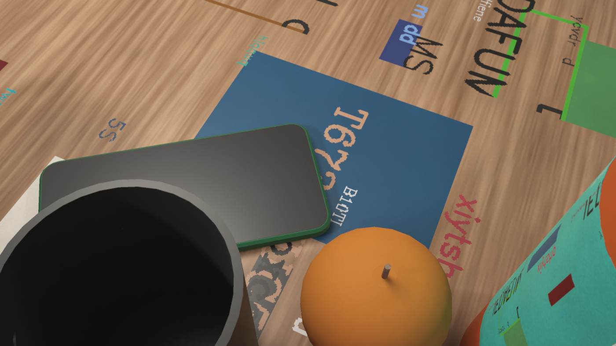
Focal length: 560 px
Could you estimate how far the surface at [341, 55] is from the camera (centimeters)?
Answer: Approx. 37.5 centimeters.
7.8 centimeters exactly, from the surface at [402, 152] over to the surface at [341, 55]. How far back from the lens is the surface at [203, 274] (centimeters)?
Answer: Approx. 23.5 centimeters.
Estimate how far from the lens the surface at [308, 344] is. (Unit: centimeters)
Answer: Approx. 25.4 centimeters.
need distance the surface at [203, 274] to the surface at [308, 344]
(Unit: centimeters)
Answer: Approx. 5.9 centimeters.
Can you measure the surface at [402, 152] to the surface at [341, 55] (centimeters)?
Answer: 7.8 centimeters.
